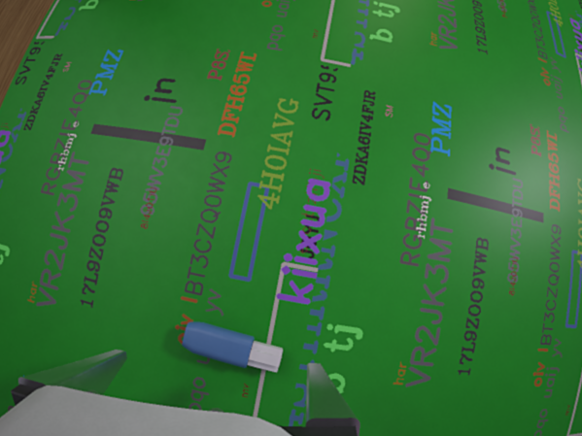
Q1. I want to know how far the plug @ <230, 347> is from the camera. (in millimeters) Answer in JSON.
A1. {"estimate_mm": 167}

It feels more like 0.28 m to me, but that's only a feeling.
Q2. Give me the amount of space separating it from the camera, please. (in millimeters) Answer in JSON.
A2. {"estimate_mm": 167}

